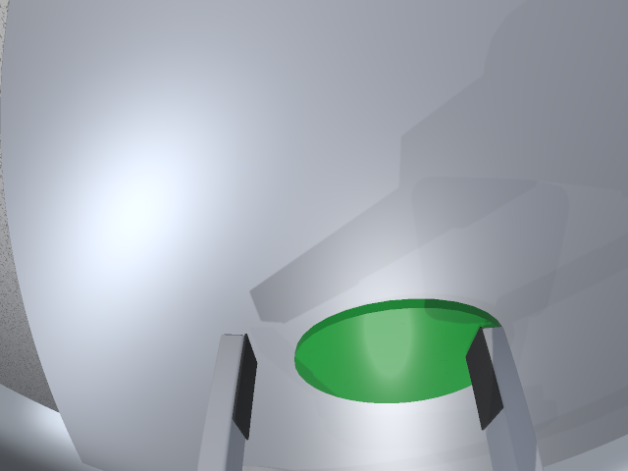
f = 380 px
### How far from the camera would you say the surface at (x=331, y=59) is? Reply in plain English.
Maybe 7.3 centimetres.

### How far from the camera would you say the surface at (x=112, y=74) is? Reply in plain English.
Maybe 7.7 centimetres.

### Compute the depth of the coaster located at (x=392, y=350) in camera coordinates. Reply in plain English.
It's roughly 14.9 centimetres from the lens.

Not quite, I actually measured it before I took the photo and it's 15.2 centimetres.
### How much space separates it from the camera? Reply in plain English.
15.2 centimetres.

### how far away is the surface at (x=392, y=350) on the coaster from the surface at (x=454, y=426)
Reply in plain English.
I get 15.1 centimetres.

